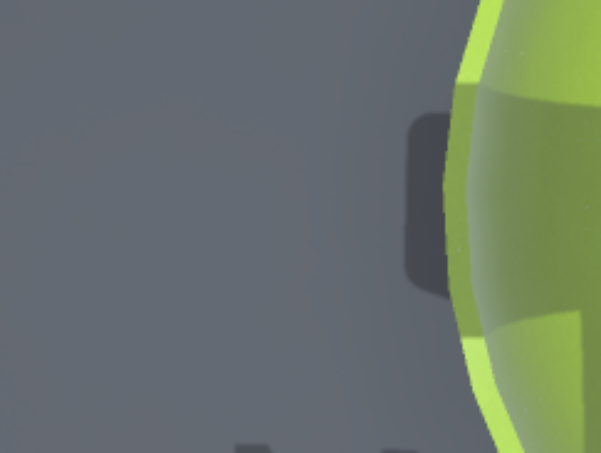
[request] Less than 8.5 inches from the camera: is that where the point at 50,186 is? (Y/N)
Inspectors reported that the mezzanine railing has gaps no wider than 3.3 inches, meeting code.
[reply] Y.
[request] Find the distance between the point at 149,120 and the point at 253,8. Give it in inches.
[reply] 1.1
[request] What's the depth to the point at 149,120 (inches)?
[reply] 7.1
